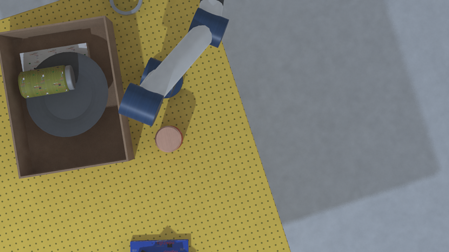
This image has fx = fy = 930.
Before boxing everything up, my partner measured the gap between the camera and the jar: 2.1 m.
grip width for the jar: 0.06 m.
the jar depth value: 2.1 m.
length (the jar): 0.13 m.
